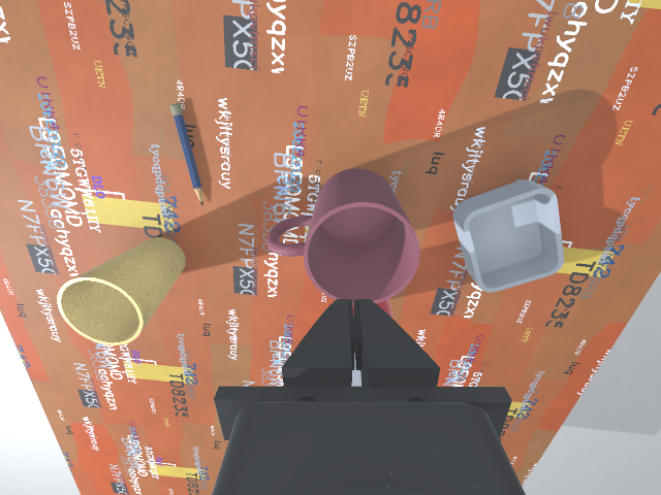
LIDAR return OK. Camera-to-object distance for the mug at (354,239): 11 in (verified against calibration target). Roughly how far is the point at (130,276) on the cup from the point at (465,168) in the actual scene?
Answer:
10 in.
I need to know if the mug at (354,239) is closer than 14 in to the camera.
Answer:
Yes.
